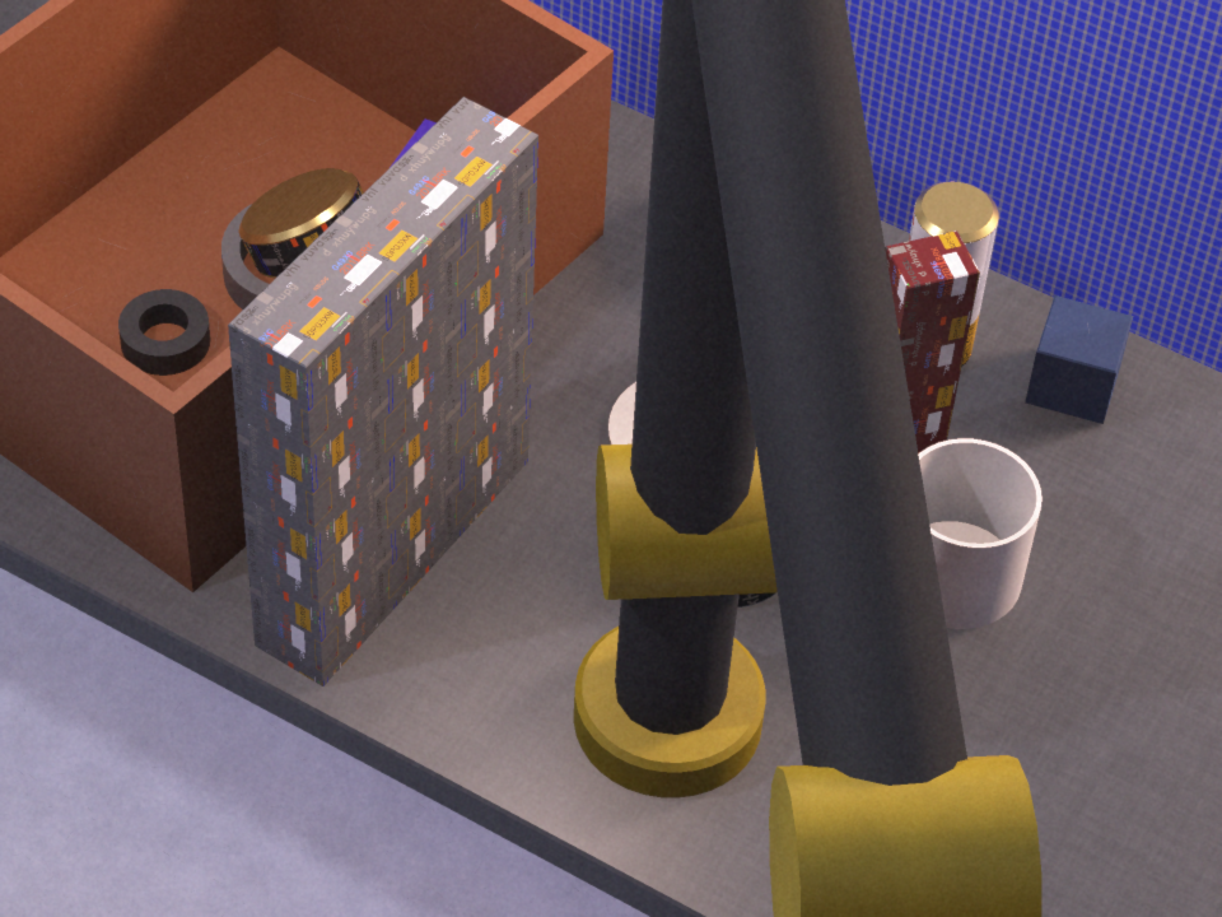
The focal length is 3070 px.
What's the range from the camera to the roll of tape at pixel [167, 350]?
2 meters
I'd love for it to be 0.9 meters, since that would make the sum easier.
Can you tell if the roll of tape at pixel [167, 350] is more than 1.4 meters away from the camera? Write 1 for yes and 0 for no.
1
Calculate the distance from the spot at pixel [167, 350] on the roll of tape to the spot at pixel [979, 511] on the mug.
0.5 meters
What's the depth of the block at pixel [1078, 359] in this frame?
2 meters
